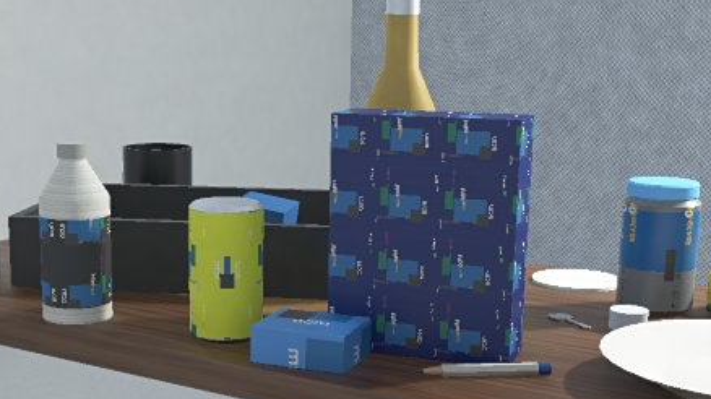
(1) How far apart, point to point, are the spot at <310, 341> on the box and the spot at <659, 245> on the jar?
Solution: 38.7cm
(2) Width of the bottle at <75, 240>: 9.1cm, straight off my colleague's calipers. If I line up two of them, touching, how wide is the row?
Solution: 18.2cm
